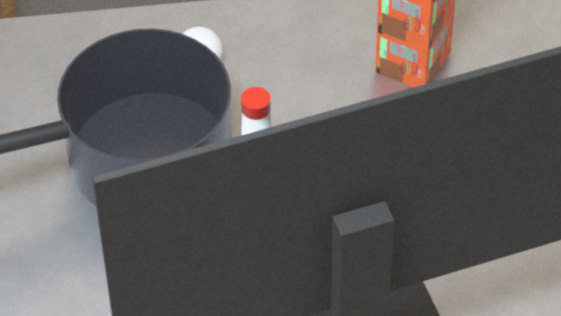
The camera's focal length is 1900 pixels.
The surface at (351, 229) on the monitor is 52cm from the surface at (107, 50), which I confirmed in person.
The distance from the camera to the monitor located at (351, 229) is 186cm.
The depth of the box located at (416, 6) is 222cm.
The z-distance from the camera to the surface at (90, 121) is 230cm.
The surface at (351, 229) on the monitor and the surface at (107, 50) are 52cm apart.
